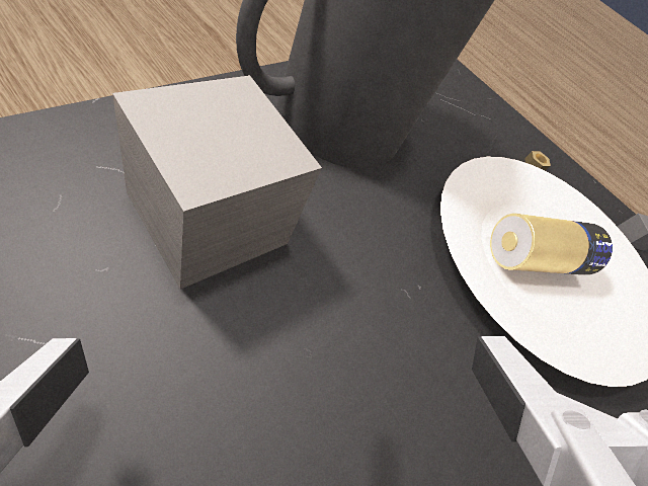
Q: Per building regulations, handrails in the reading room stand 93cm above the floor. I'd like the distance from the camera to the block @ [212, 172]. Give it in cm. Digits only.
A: 13.4
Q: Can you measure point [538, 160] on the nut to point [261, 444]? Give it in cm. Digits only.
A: 29.1
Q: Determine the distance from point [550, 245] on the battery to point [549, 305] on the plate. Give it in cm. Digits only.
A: 4.1
